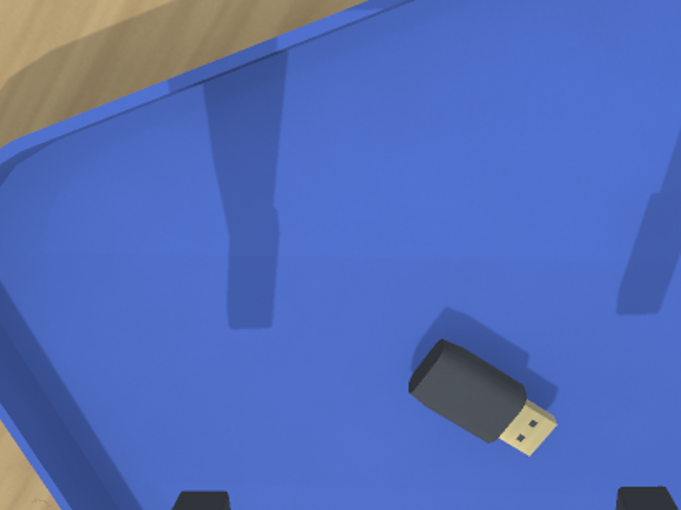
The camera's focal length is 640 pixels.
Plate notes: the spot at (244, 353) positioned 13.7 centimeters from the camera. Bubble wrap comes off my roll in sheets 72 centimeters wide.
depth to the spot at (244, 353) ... 13.7 centimeters
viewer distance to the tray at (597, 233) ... 12.2 centimeters
